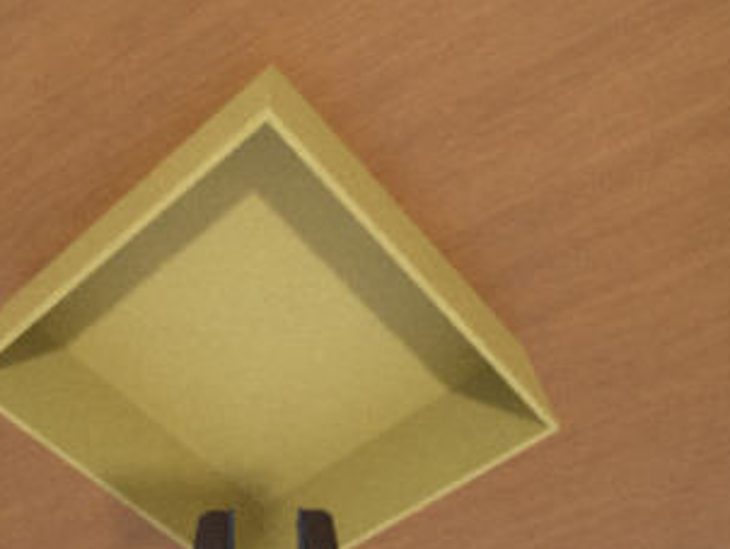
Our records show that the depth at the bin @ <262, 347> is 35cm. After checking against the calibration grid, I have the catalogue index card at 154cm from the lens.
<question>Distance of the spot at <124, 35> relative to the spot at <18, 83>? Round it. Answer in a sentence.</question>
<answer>It comes to 5cm.</answer>
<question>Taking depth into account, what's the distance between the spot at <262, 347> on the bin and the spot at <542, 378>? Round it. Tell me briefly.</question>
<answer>Straight line: 14cm.</answer>
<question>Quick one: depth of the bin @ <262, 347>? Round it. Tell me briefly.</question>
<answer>From what you told me, 35cm.</answer>
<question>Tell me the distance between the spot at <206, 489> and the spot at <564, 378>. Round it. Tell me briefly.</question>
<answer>Straight line: 19cm.</answer>
